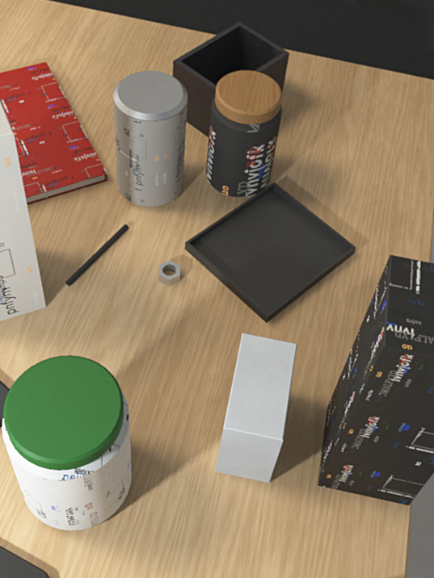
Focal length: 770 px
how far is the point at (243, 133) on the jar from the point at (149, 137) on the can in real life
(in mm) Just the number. 86
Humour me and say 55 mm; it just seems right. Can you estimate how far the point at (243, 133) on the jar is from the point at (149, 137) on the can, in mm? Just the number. 86
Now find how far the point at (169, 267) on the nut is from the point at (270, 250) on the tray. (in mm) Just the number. 99
